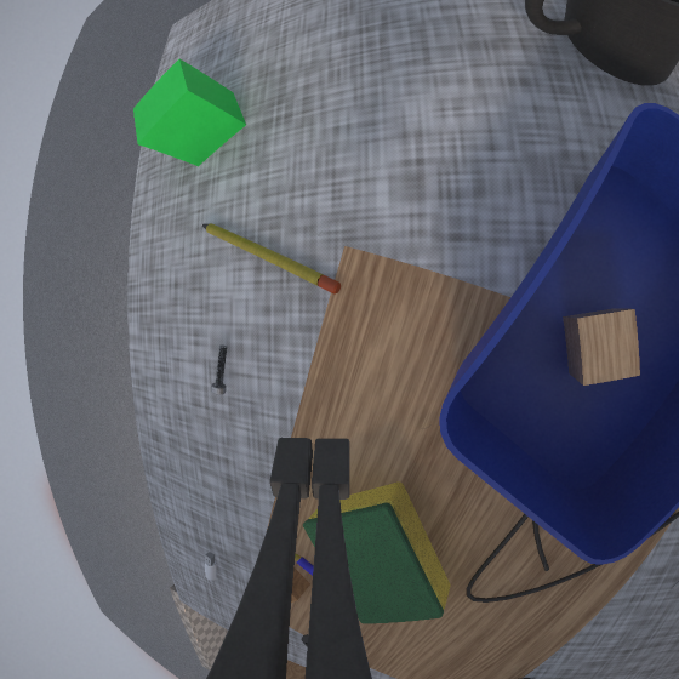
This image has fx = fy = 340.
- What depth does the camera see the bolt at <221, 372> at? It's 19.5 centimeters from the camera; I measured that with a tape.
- 19.5 centimeters
